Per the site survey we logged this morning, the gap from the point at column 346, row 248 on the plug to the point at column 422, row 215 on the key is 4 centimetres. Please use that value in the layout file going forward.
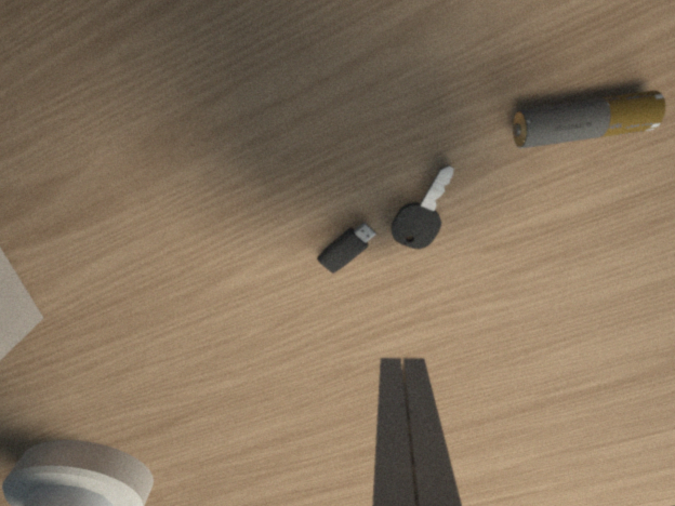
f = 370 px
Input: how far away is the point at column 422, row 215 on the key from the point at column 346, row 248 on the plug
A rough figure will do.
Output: 4 centimetres.
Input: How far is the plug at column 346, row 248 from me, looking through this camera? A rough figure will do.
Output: About 18 centimetres.
